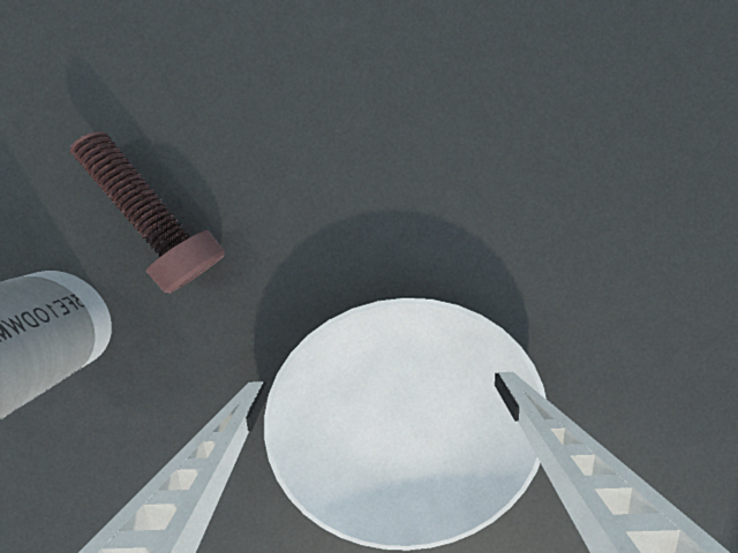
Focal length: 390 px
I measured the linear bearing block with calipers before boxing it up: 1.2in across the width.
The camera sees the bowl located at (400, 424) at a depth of 9.9in.
